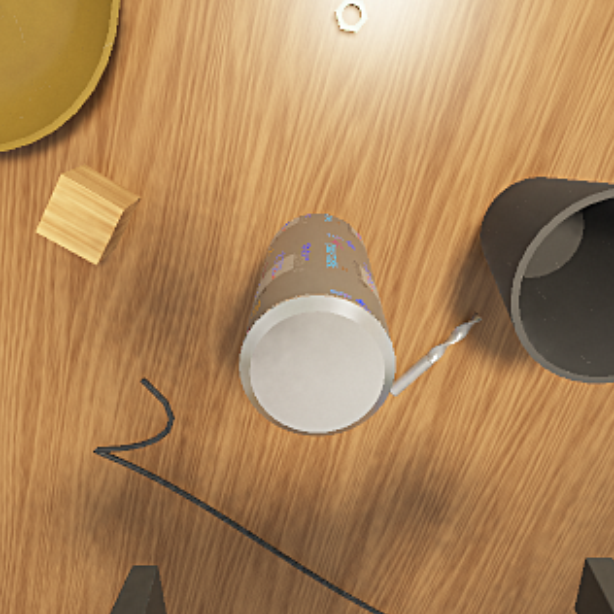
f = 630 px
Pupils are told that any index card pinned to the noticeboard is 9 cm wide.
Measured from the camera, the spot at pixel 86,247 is 30.1 cm away.
